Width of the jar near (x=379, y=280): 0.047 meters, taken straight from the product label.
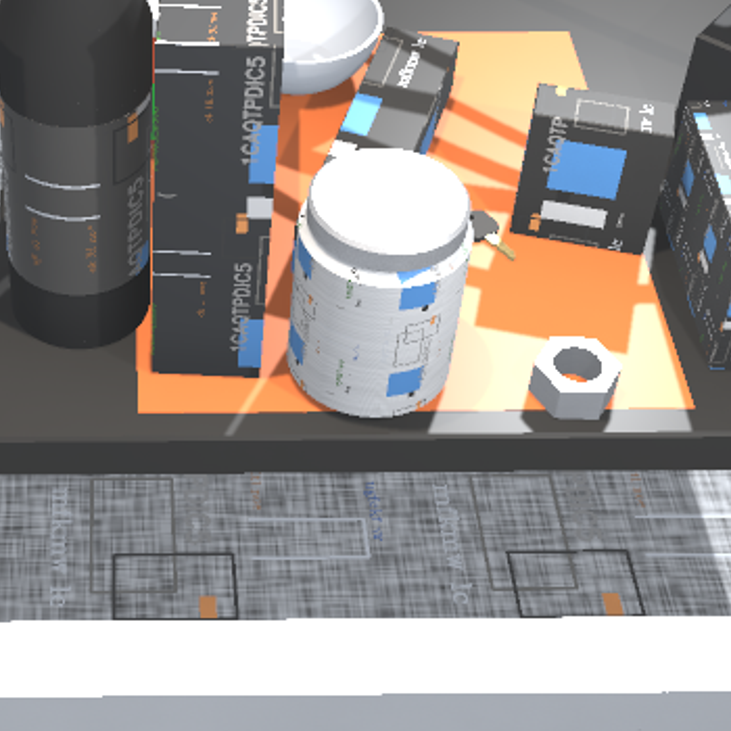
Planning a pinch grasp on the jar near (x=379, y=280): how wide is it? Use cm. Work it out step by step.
Physical size = 4.7 cm (given)
So the width is 4.7 cm.
